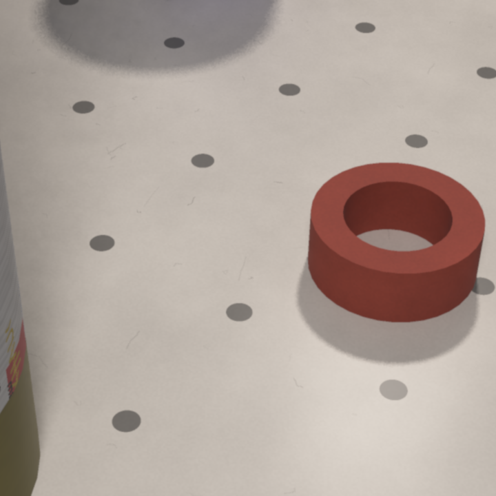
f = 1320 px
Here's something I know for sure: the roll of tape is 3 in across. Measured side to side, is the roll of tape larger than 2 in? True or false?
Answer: True
